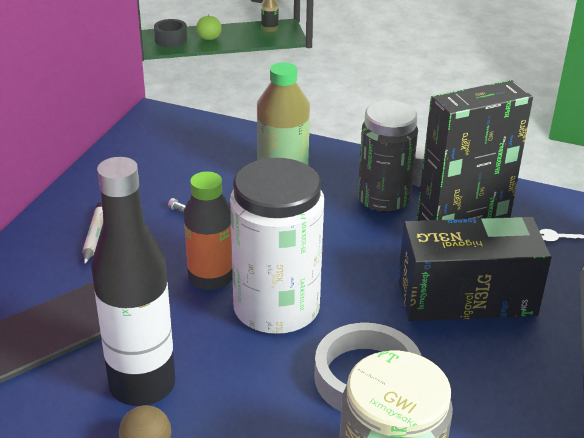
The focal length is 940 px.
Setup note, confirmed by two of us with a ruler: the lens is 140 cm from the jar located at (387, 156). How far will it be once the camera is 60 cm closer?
80 cm.
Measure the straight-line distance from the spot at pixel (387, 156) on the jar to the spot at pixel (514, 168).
Approximately 18 cm.
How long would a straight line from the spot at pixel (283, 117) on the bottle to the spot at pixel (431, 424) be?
Approximately 64 cm.
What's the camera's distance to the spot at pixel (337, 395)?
Approximately 113 cm.
